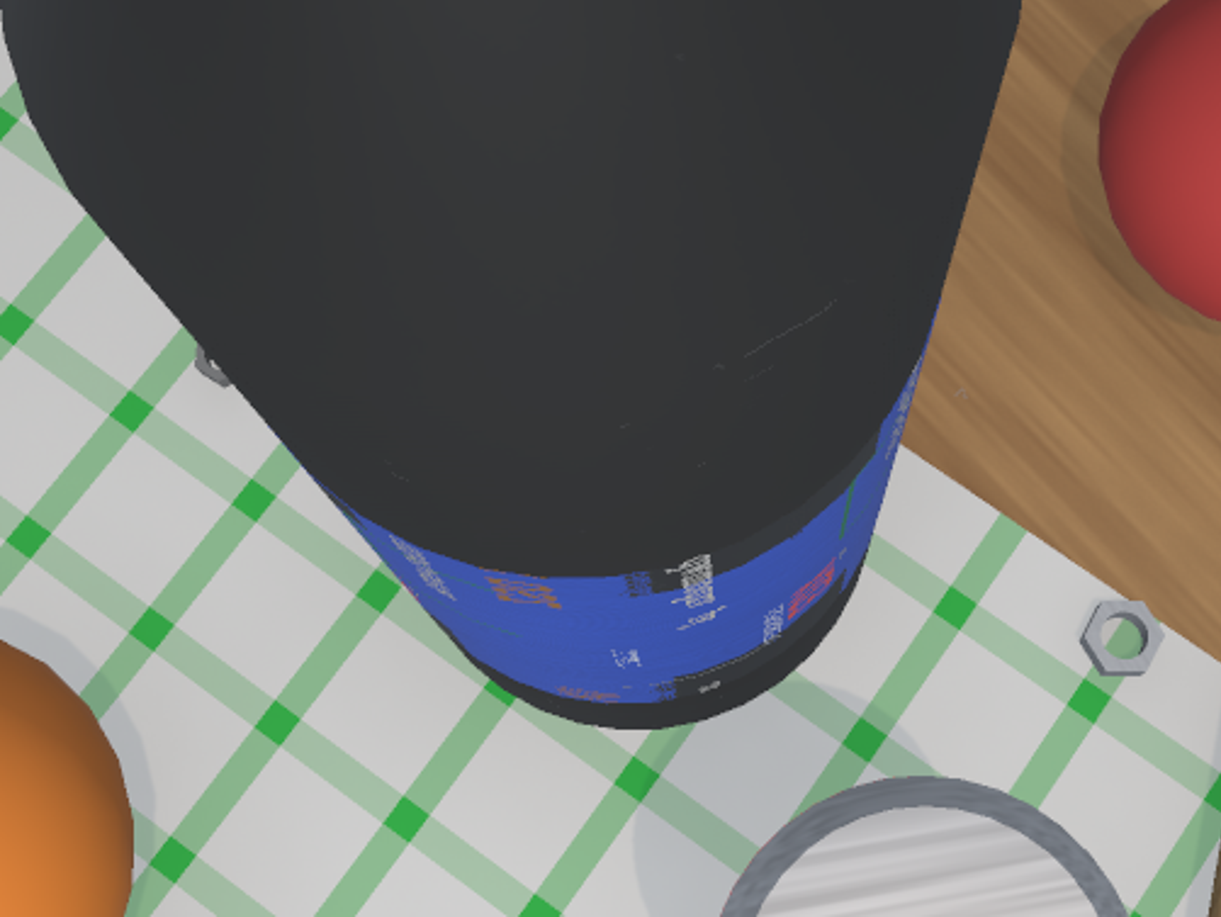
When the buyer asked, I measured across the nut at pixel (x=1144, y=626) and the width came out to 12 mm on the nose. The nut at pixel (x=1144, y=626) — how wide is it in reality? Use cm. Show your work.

Physical span = 1.2 cm (from the question)
No estimate is needed, so the answer is 1.2 cm.
